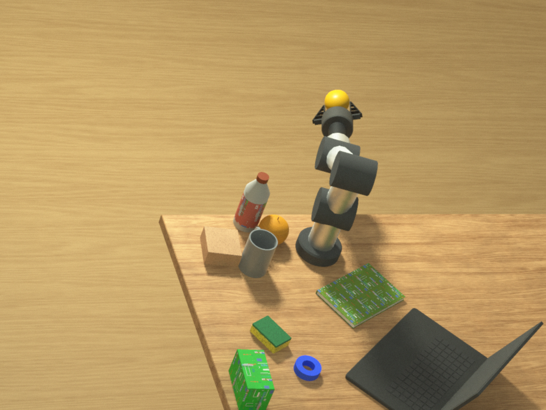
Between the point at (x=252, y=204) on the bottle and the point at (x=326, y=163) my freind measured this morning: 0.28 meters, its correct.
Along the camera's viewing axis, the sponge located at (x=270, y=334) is 5.13 meters out.
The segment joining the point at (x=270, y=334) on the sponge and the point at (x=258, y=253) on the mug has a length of 0.25 meters.
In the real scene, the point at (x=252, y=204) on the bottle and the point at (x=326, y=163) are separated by 0.28 meters, point to point.
